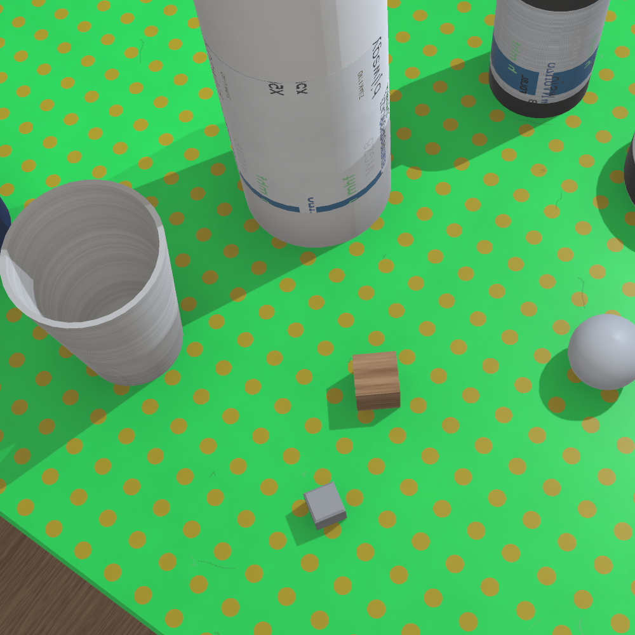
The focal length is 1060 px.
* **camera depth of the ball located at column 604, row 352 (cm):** 53.3
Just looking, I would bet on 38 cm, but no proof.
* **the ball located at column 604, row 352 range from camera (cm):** 53.3
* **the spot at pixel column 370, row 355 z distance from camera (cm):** 55.8
